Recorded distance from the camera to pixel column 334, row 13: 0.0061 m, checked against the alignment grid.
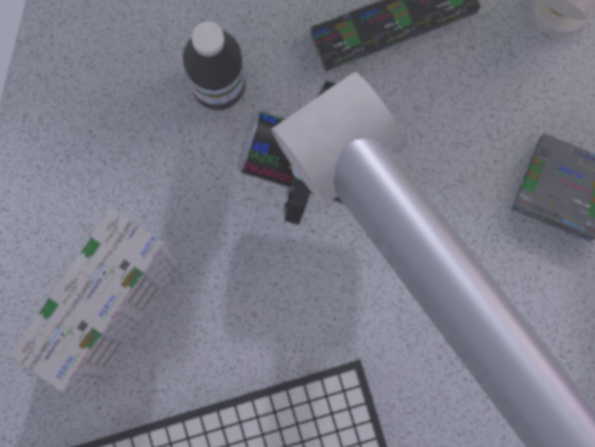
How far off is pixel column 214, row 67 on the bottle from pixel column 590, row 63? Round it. Approximately 0.4 m.
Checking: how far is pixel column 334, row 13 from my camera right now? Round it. That 0.0061 m doesn't fit this picture. I'd estimate 1.8 m.
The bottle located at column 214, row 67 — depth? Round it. Approximately 1.7 m.
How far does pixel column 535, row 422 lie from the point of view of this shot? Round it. Approximately 1.2 m.
